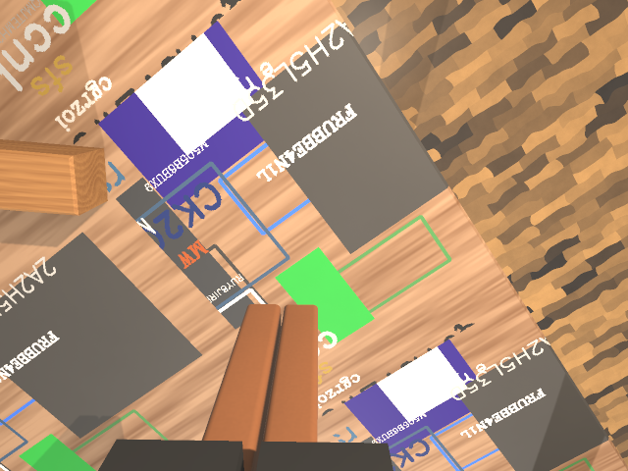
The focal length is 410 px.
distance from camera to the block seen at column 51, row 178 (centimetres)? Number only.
20.5
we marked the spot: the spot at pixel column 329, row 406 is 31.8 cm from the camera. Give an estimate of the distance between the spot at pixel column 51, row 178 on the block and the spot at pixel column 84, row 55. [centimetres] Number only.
7.6
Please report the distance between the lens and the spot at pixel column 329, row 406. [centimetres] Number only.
31.8
